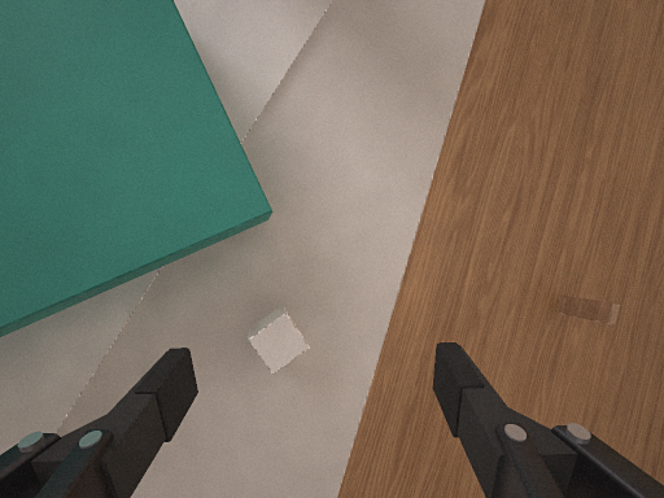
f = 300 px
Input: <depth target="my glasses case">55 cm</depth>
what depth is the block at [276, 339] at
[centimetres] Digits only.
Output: 14.8
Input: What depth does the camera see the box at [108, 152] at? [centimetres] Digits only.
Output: 11.1
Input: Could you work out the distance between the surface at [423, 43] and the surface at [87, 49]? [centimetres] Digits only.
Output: 17.7
